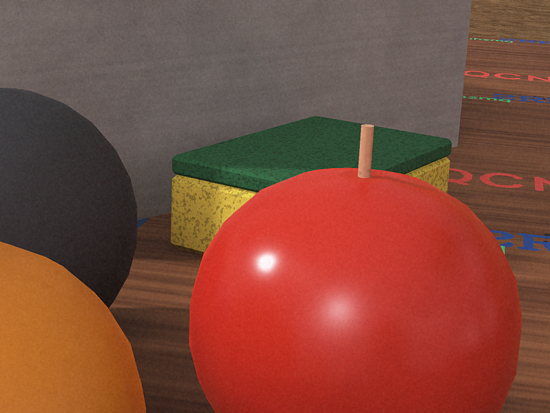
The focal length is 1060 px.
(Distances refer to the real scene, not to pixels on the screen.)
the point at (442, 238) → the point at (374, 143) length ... 7 inches
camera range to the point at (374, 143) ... 15 inches
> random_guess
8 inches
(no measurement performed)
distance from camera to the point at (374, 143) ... 15 inches
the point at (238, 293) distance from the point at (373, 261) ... 1 inch
